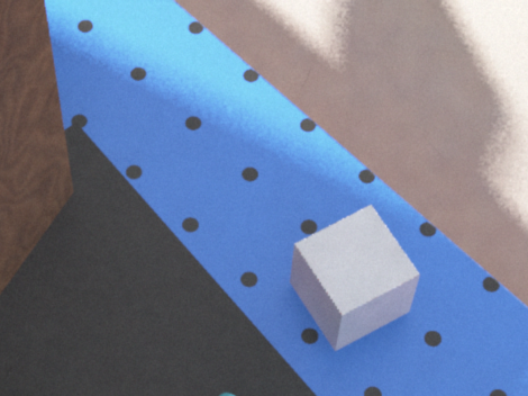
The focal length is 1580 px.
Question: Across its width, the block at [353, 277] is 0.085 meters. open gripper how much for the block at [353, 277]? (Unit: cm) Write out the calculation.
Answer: True size = 8.5 cm (your figure)
There's nothing to calculate: the width is 8.5 cm.
